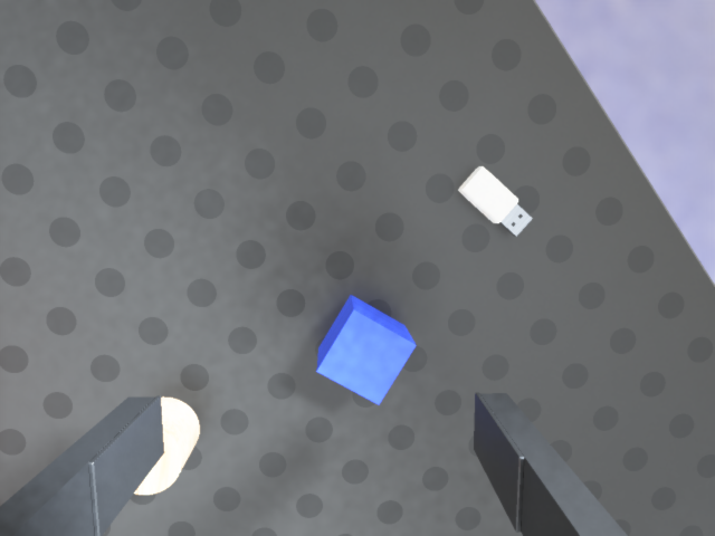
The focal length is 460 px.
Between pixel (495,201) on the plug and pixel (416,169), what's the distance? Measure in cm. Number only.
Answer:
4.2
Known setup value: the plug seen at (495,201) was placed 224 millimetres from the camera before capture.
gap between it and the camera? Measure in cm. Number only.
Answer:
22.4
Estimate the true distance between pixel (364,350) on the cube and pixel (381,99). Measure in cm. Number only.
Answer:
12
